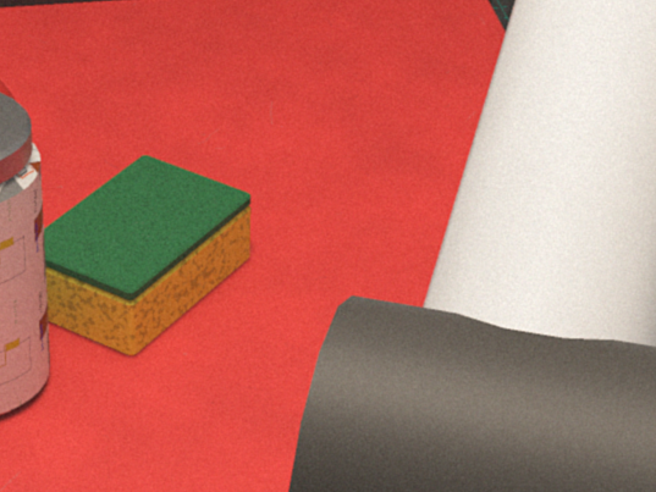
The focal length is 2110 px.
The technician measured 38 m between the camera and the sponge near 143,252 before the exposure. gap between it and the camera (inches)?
38 m can't be right. It looks like about 38.4 inches.
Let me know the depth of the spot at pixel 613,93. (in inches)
Roughly 22.6 inches.
